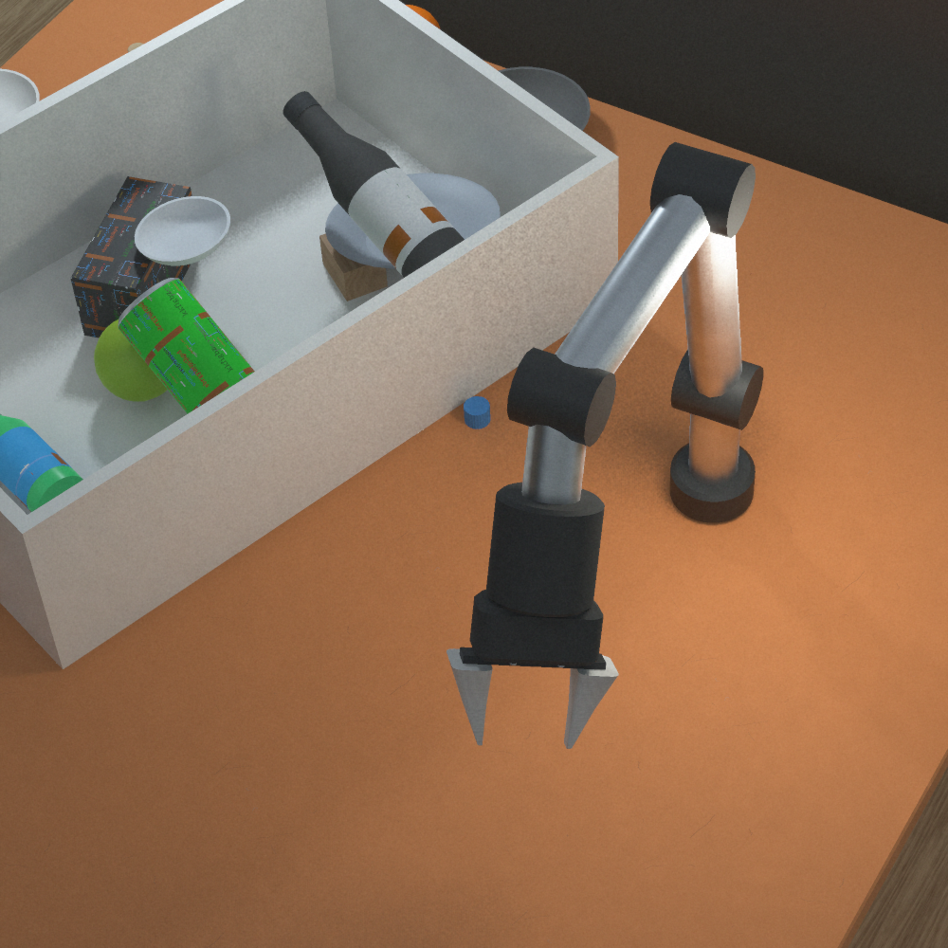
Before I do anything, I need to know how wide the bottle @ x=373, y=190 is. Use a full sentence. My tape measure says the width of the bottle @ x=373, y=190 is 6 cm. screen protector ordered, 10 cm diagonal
The span of the bottle @ x=373, y=190 from edge to edge is 6 cm.

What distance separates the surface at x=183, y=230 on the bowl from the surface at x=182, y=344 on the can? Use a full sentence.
Measured point to point, the surface at x=183, y=230 on the bowl and the surface at x=182, y=344 on the can are 18 cm apart.

